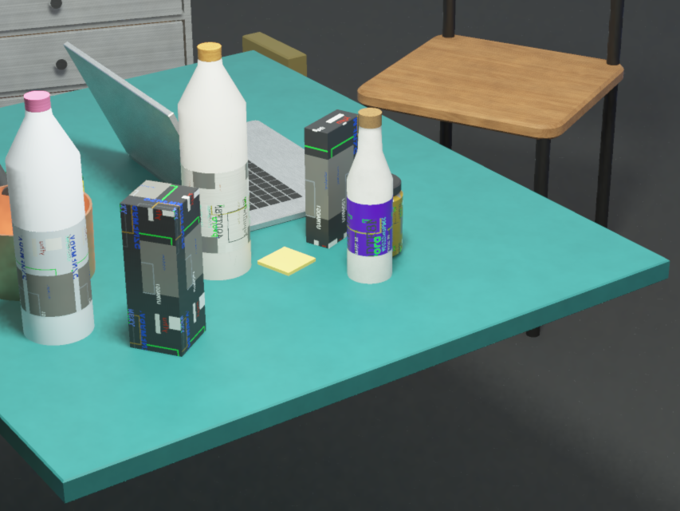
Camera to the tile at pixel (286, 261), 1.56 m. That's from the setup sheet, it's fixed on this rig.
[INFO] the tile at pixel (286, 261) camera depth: 1.56 m
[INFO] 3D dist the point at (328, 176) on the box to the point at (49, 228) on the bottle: 0.31 m
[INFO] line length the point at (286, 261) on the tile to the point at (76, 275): 0.24 m
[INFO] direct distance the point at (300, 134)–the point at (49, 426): 0.65 m
